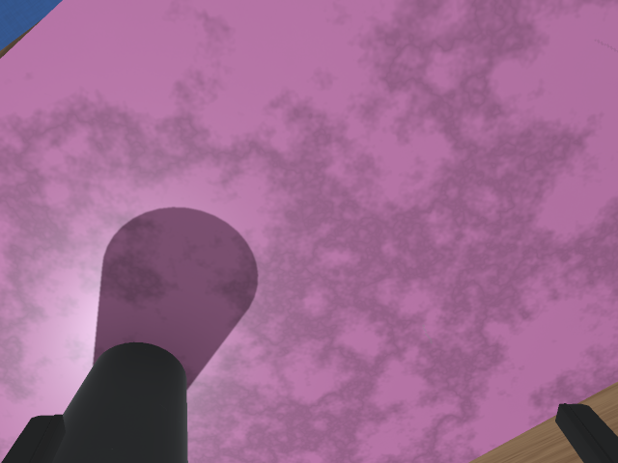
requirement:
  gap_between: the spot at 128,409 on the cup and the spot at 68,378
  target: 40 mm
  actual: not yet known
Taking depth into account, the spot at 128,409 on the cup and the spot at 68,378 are 71 mm apart.
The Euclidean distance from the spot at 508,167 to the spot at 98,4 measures 174 mm.
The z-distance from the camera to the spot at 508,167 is 242 mm.
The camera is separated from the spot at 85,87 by 212 mm.
